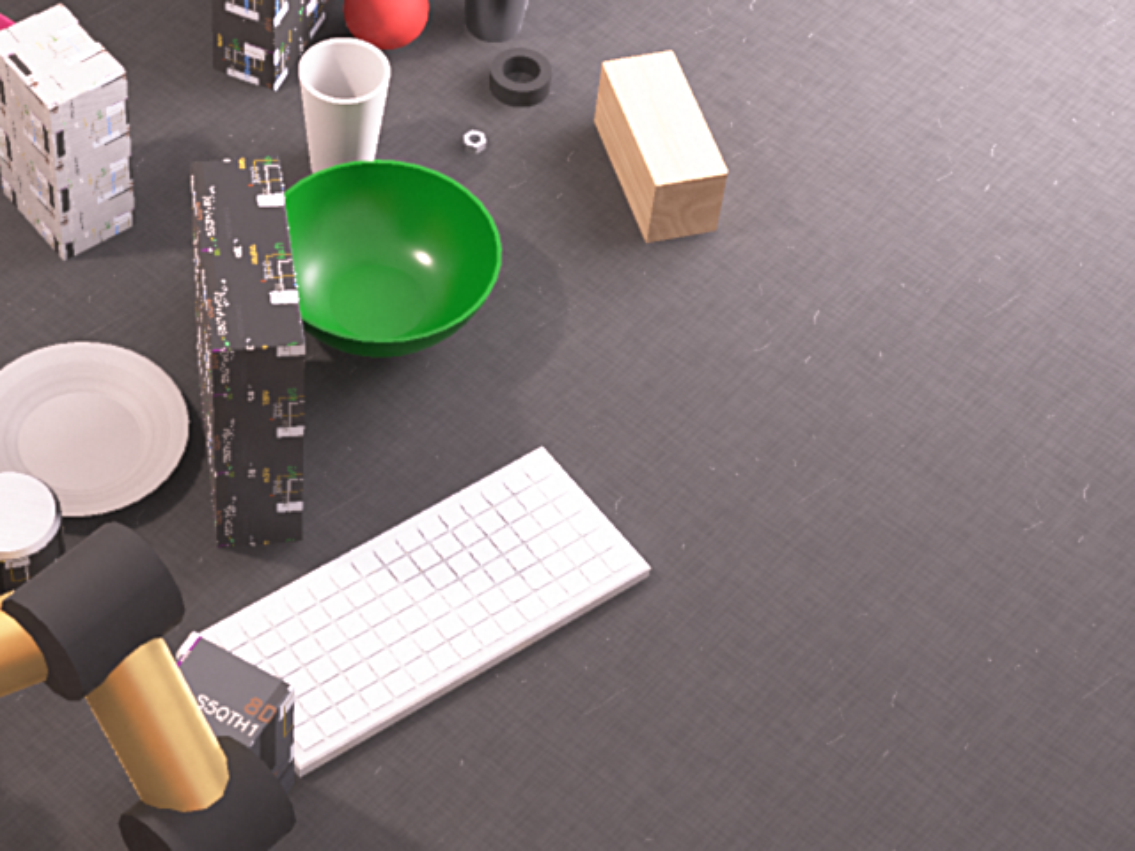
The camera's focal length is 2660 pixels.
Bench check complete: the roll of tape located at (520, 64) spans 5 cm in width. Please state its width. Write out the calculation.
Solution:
Physical size = 5.0 cm (from the question)
There's nothing to calculate: the width is 5.0 cm.
